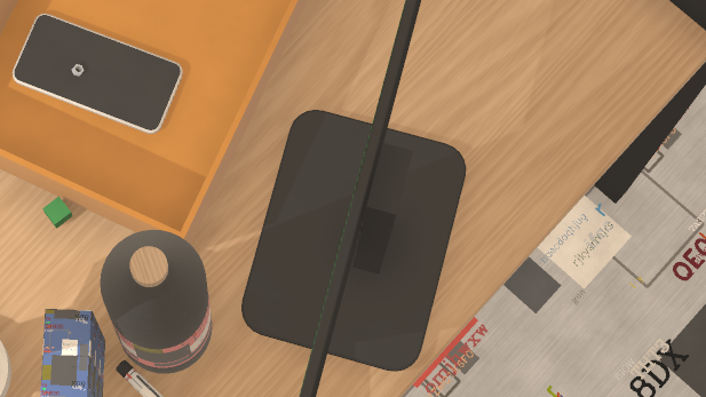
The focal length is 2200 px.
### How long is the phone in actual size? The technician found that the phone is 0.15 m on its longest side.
0.15 m.

